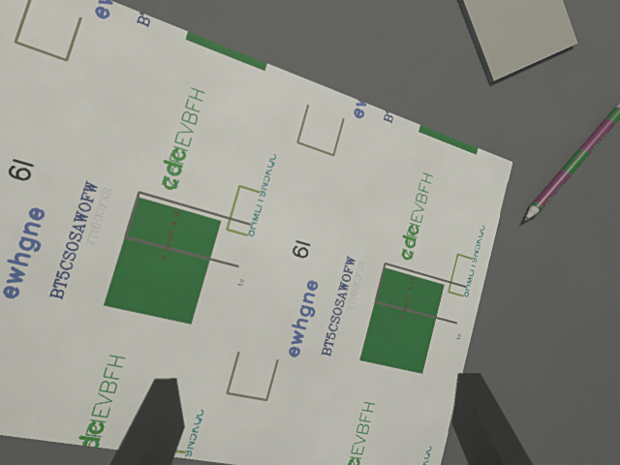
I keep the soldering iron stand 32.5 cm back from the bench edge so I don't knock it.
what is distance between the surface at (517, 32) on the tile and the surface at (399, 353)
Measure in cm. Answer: 21.5 cm
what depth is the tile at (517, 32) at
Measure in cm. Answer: 26.3 cm
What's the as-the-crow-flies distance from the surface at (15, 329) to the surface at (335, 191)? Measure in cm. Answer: 17 cm
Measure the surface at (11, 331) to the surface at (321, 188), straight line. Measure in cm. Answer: 16.5 cm
